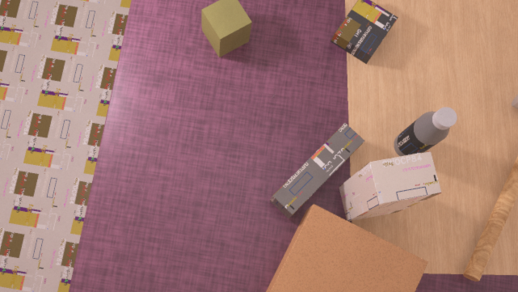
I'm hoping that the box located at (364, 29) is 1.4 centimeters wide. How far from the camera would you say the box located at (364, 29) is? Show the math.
Real span ≈ 7.3 cm
Opposite edges: (346, 17), (381, 41)
Span in the image = √((381 - 346)² + (41 - 17)²) = 42 px
Focal length ≈ 480 px
Depth = focal length × real span / span in the image = 480 × 7.3 / 42 = 83.4 cm
